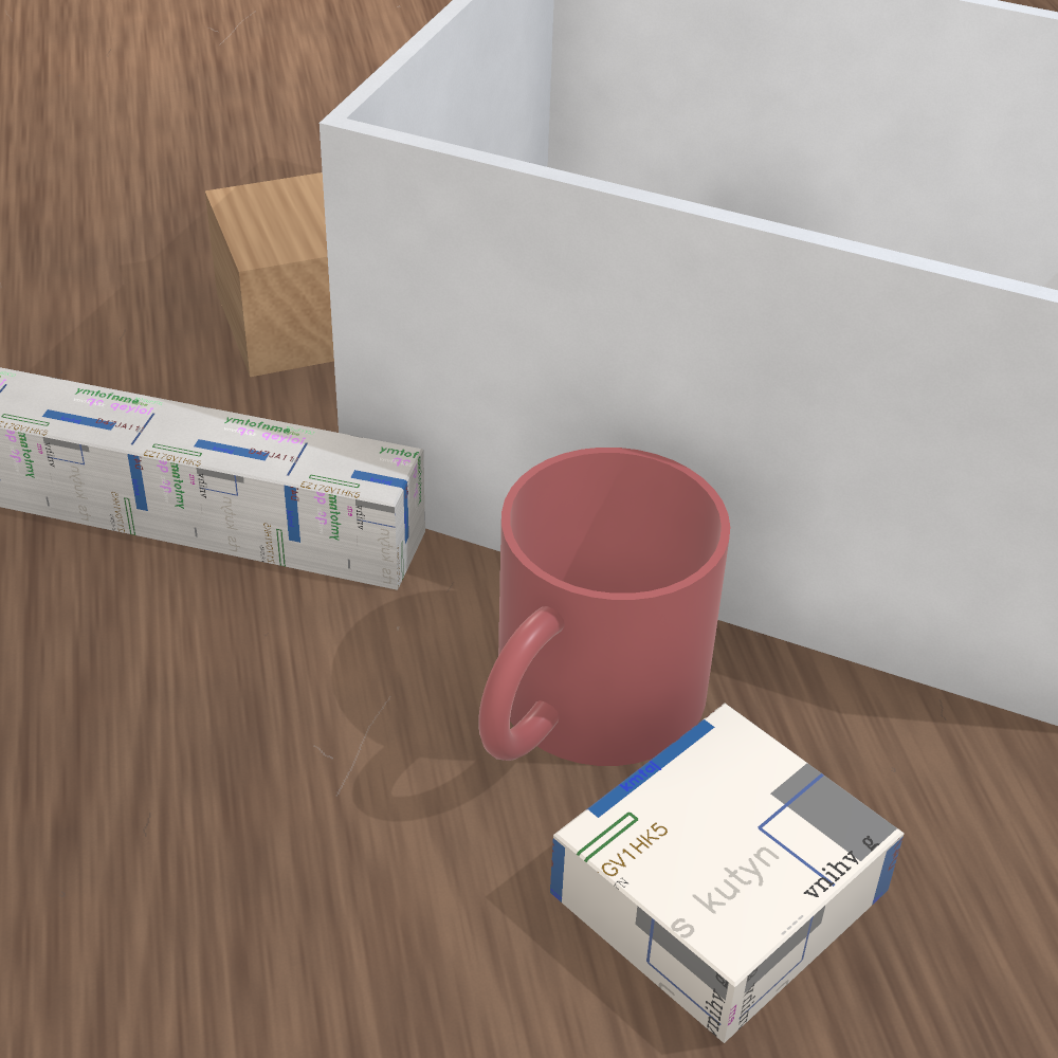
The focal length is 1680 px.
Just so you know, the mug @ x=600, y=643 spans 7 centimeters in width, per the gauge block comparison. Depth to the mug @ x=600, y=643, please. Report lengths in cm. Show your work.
Real size ≈ 7.0 cm, as given
Edge pixels: (499, 596), (716, 621)
Size in the image = √((716 − 499)² + (621 − 596)²) = 218 px
Distance from the camera = focal length × real size ÷ size in the image = 1680 × 7.0 ÷ 218 = 53.9 cm
